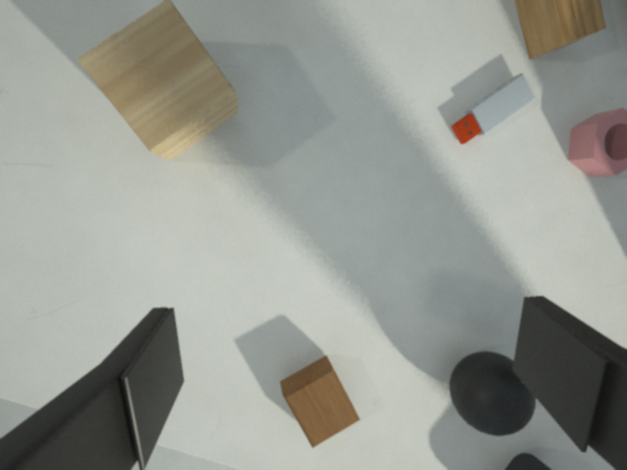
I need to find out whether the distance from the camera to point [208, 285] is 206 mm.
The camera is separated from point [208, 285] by 193 mm.
